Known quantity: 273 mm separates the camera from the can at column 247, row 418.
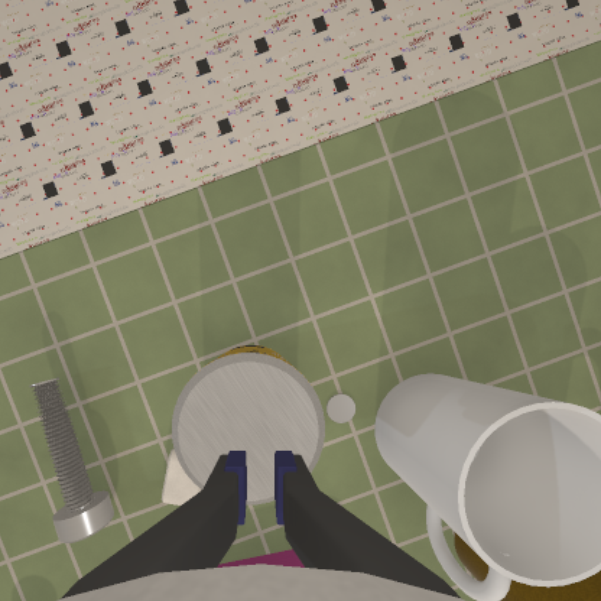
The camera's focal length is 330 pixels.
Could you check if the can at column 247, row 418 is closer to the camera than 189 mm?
no
